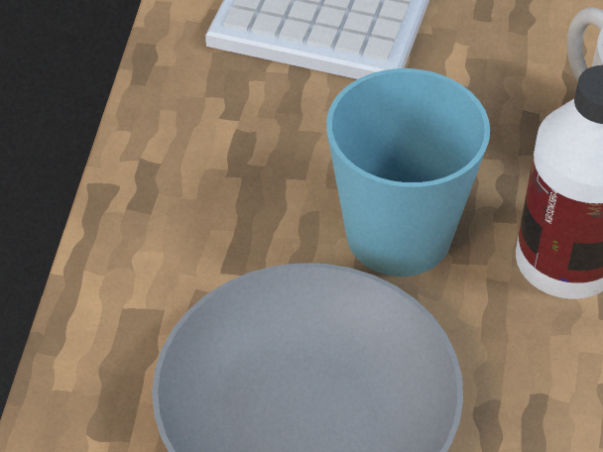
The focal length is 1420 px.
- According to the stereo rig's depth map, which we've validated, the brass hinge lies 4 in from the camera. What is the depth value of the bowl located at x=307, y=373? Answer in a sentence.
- It's about 30 in away.
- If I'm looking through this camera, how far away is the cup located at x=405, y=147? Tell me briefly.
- 33 in from the camera.
